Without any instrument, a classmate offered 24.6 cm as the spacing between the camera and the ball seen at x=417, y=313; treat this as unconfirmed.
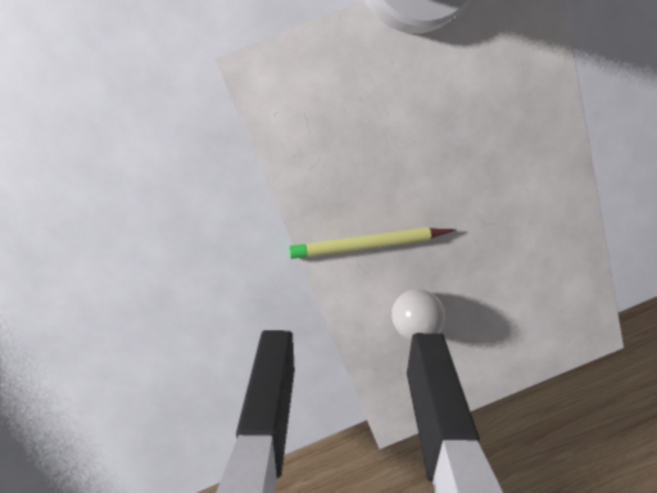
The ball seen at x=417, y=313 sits 29.7 cm from the camera.
